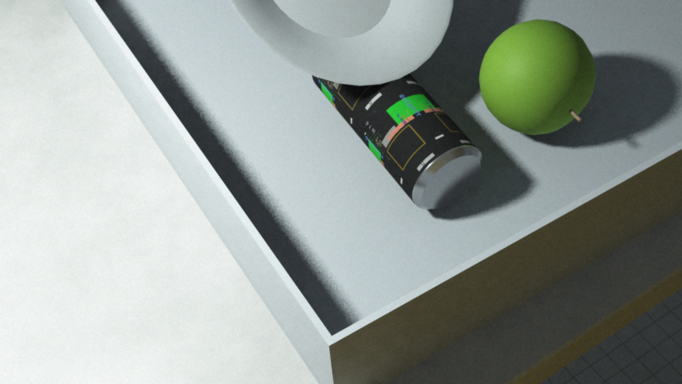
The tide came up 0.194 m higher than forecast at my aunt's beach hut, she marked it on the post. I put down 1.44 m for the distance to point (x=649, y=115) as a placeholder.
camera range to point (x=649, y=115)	0.79 m
